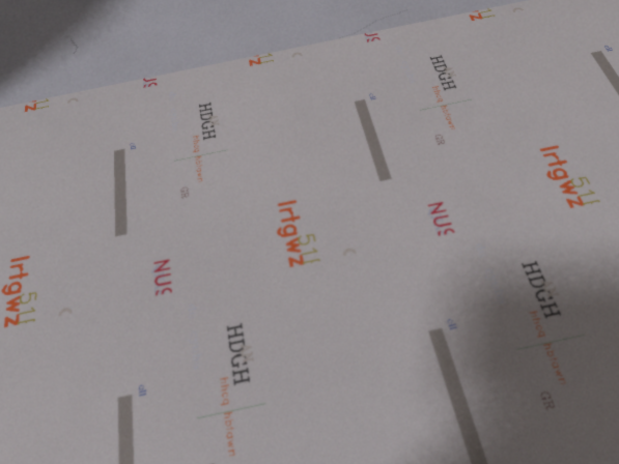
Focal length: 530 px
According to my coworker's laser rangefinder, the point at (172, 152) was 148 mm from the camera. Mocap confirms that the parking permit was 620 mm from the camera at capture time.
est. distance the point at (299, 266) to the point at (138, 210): 47 mm
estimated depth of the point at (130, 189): 143 mm
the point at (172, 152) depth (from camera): 148 mm
